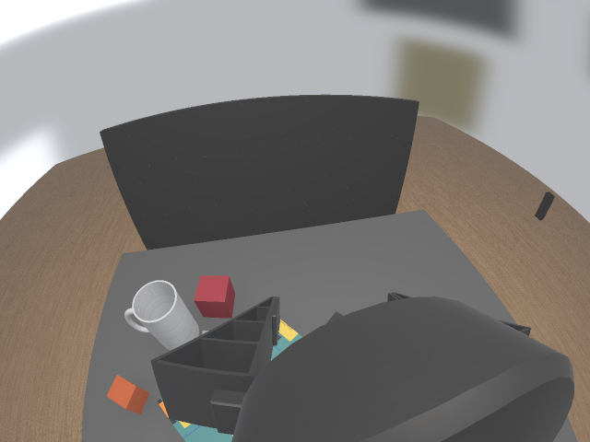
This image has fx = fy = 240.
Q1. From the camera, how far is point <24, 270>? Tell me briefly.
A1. The camera is 119.1 centimeters from point <24, 270>.

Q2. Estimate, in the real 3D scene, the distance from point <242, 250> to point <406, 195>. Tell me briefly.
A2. Close to 184.7 centimeters.

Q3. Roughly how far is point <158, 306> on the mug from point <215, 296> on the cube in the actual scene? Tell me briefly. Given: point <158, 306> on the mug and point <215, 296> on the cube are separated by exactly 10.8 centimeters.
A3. According to the information above, 10.8 centimeters.

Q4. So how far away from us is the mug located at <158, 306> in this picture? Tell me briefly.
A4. Depth: 35.6 centimeters.

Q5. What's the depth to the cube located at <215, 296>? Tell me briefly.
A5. It's 37.5 centimeters away.

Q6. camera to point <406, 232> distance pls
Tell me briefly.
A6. The depth is 58 centimeters.

